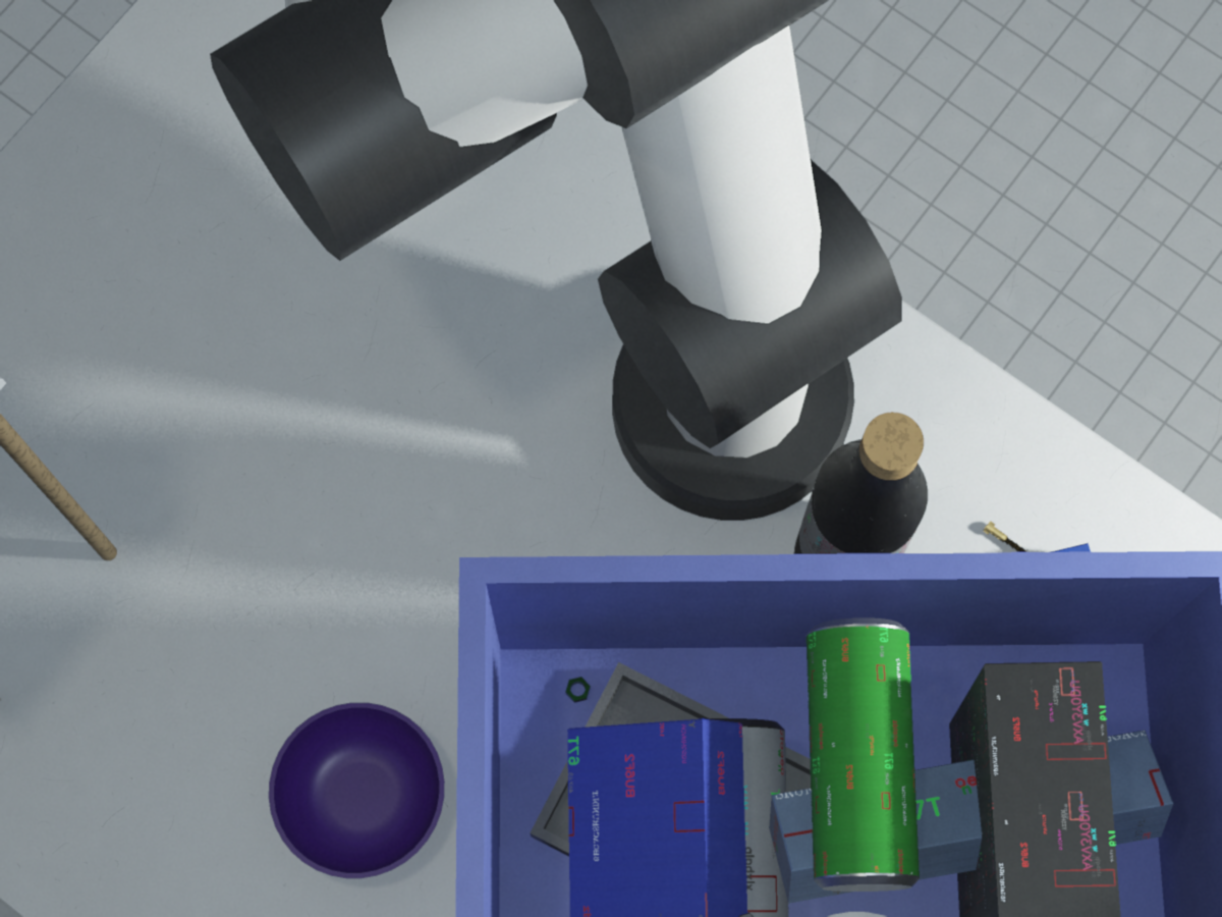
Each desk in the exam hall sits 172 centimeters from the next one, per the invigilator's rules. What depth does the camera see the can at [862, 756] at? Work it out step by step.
True size ≈ 5.2 cm
Edges: (810, 757), (914, 752)
Size in pixels = sqrt((914 - 810)^2 + (757 - 752)^2) = 104 px
Focal length ≈ 2220 px
Distance from the camera = focal length * true size / size in pixels = 2220 * 5.2 / 104 = 111.0 cm
